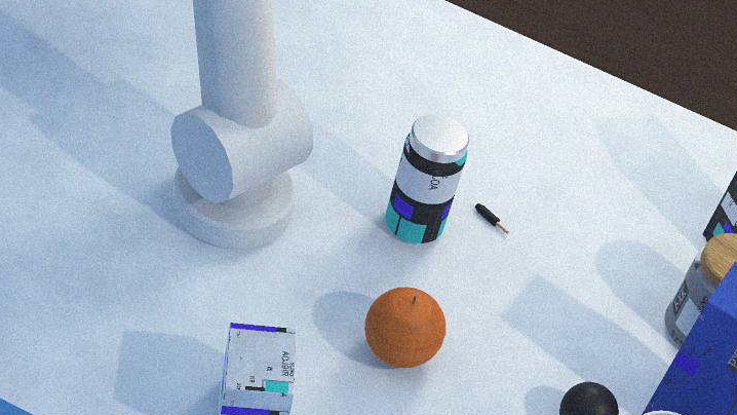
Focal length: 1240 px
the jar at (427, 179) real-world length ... 0.141 meters.
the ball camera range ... 1.165 meters.
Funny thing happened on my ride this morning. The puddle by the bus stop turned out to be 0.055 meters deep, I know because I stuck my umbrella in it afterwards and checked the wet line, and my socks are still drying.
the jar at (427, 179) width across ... 0.063 meters.
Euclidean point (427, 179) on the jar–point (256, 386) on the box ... 0.311 meters.
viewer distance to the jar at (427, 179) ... 1.256 meters.
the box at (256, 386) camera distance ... 1.051 meters.
